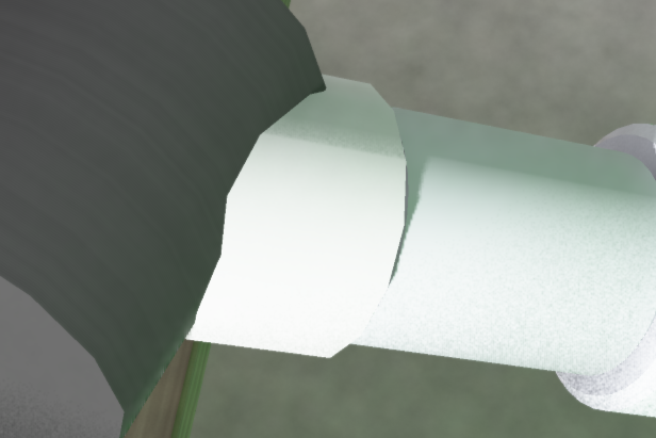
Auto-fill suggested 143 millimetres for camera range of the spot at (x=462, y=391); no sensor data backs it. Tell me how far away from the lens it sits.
about 1942 millimetres
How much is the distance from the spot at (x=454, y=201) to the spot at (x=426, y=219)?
about 9 millimetres
